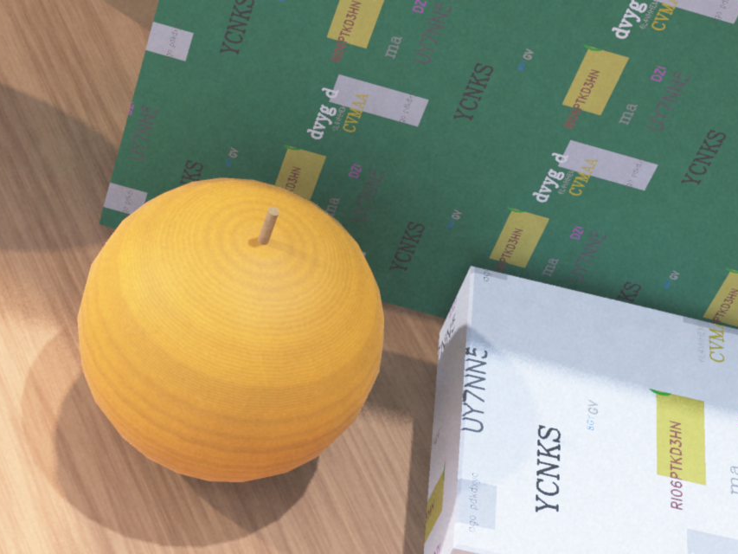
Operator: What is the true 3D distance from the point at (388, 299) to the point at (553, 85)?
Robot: Approximately 8.8 cm
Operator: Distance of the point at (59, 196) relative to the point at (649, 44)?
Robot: Approximately 16.2 cm
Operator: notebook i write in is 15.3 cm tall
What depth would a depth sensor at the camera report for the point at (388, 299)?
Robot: Approximately 58.9 cm
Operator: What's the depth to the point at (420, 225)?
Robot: Approximately 56.7 cm
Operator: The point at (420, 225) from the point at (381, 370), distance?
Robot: Approximately 3.9 cm
